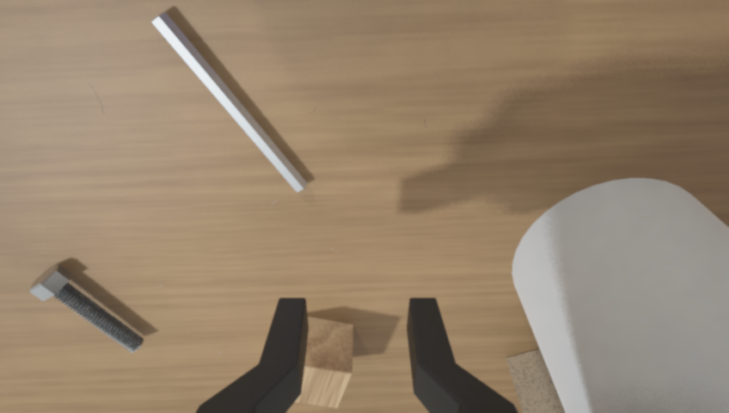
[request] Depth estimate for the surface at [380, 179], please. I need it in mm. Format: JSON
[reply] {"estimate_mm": 163}
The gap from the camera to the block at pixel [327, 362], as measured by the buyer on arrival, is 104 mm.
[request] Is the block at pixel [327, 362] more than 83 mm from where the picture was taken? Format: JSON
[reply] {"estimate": true}
